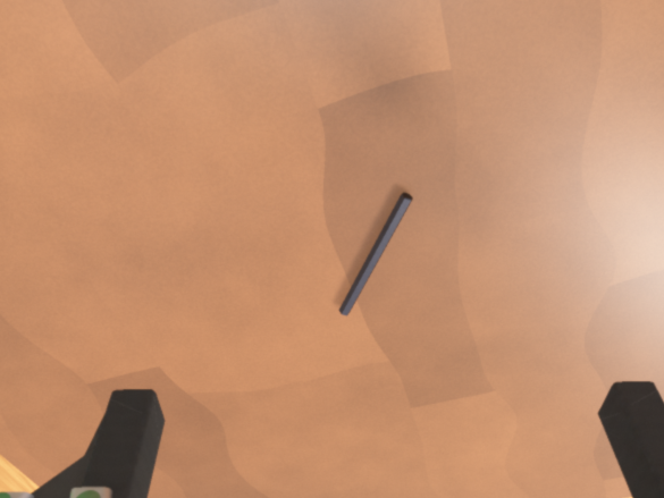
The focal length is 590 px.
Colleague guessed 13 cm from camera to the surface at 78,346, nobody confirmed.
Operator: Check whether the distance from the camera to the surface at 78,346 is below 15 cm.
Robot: no
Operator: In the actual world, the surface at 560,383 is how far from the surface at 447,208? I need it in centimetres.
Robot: 9
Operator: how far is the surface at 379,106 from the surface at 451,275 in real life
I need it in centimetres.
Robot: 6
